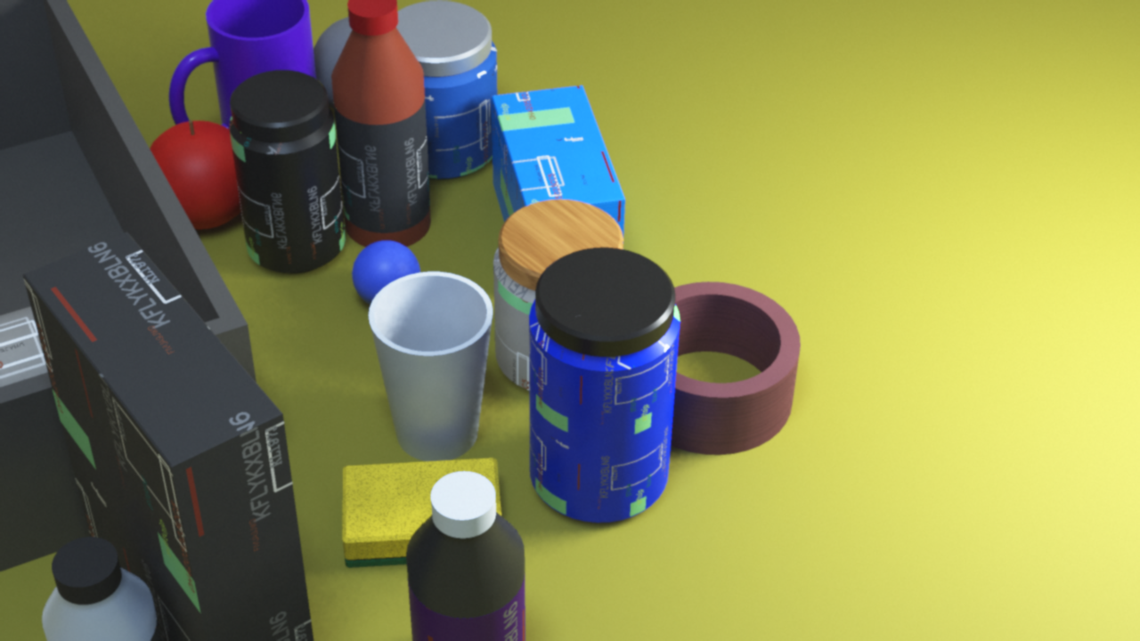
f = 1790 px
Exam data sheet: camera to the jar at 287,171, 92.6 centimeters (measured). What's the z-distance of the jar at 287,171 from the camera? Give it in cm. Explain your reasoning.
Depth: about 92.6 cm (your figure)
Answer: 92.6 cm
